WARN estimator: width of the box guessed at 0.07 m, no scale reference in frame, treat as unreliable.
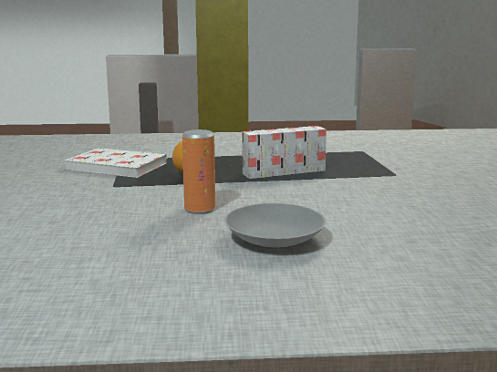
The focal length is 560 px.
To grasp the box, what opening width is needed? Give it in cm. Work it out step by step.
Depth ≈ 114.8 cm
Opposite edges: (282, 129), (286, 174)
Apparent size = √((286 - 282)² + (174 - 129)²) = 45 px
Real size = depth · apparent size / focal length = 114.8 · 45 / 560 = 9.2 cm
